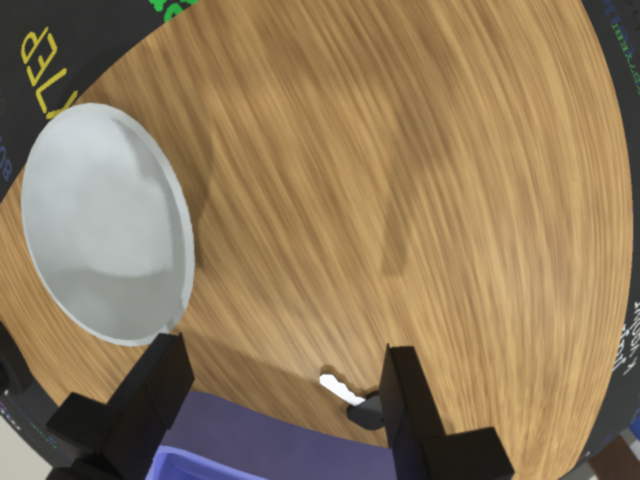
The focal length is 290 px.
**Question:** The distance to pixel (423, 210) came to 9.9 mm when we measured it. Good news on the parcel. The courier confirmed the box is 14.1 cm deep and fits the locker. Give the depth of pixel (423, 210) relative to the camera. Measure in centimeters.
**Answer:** About 9.9 cm, going by the photo. Is 9.9 mm a typo?

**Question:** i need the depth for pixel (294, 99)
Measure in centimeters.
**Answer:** Approximately 8.9 cm.

